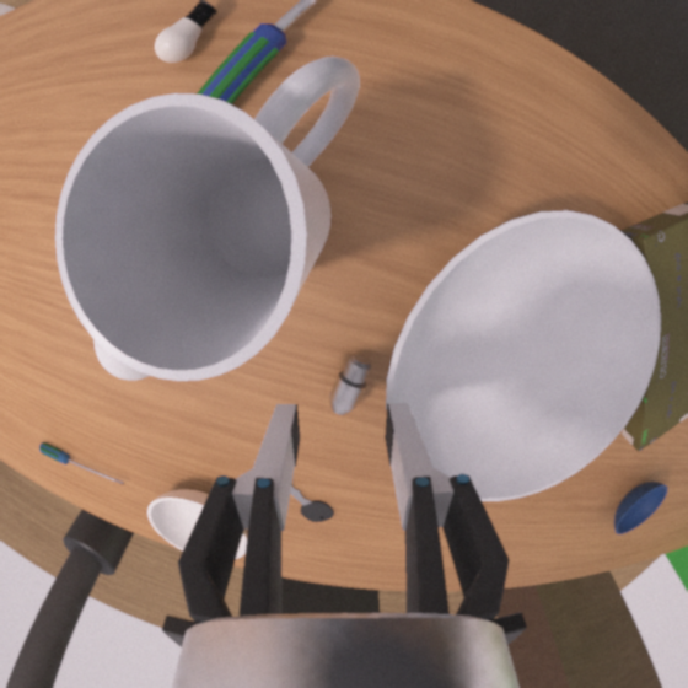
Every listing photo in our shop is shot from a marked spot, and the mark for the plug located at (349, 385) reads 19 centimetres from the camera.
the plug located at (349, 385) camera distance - 19 centimetres.
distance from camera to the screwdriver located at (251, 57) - 12 centimetres.
